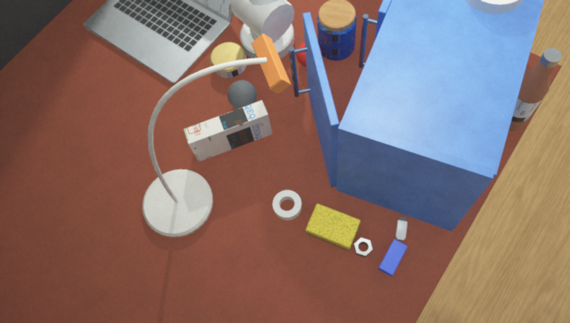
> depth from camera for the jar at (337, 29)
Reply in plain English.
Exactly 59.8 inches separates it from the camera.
The jar at (337, 29) is at a depth of 59.8 inches.
